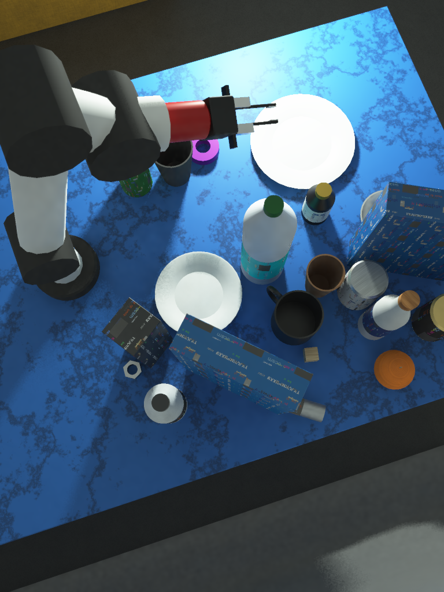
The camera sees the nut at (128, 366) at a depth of 105 cm.
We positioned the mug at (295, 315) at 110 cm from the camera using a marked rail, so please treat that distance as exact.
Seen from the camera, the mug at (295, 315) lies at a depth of 110 cm.
